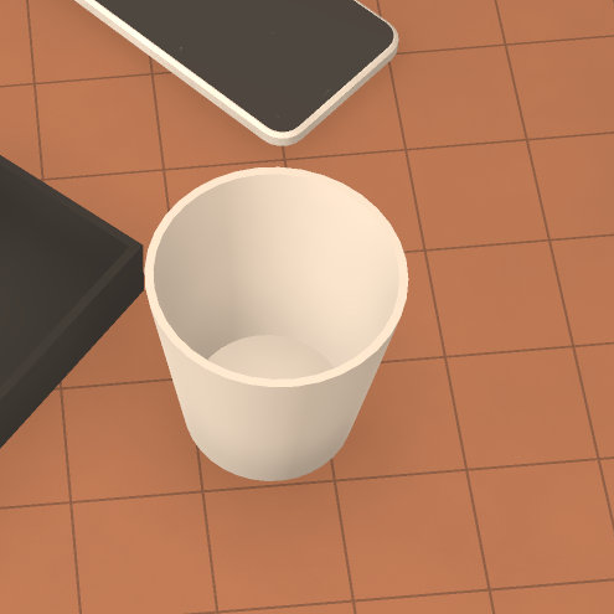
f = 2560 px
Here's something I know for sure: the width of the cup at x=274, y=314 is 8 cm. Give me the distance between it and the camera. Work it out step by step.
Physical size = 8.0 cm (as stated)
Endpoints: (145, 265), (378, 368)
Size in pixels = sqrt((378 - 145)^2 + (368 - 265)^2) = 255 px
Distance = focal length * physical size / size in pixels = 2560 * 8.0 / 255 = 80.3 cm
